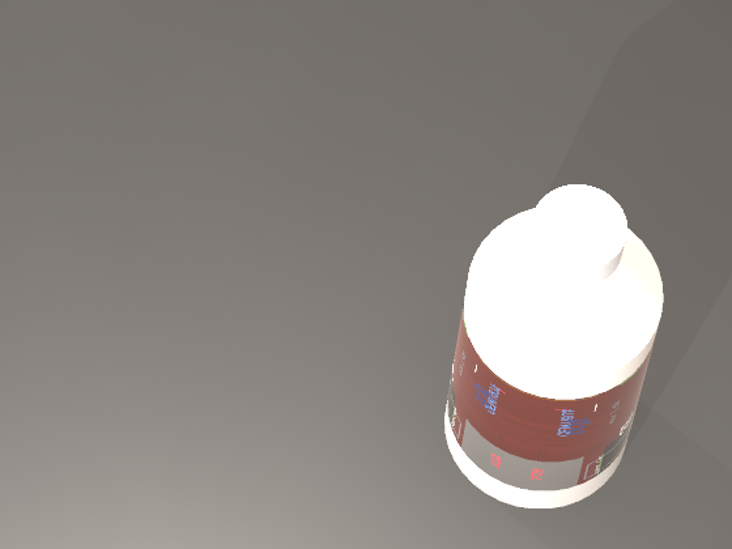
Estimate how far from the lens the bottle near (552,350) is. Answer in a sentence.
Along the camera's viewing axis, the bottle near (552,350) is 1.24 m out.
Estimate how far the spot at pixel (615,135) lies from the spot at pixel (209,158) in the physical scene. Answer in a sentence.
The straight-line distance between the spot at pixel (209,158) and the spot at pixel (615,135) is 0.15 m.
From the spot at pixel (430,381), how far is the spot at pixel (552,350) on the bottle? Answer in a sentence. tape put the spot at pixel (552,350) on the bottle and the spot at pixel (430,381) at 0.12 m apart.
The spot at pixel (552,350) on the bottle and the spot at pixel (430,381) are 0.12 m apart.
